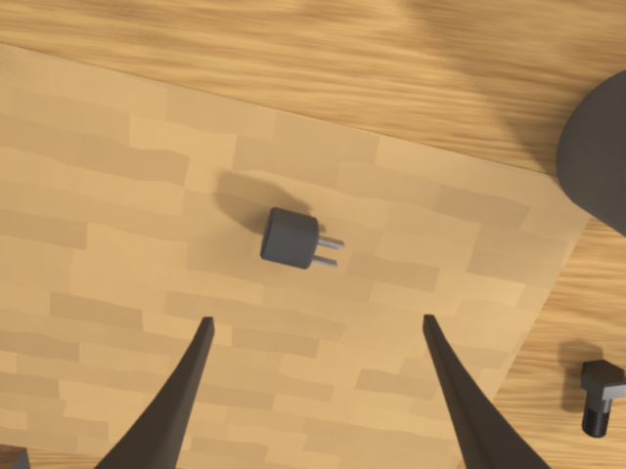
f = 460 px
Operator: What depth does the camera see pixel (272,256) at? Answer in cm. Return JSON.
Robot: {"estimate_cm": 24.5}
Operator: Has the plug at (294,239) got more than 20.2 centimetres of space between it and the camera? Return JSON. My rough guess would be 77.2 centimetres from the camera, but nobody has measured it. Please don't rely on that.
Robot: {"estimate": true}
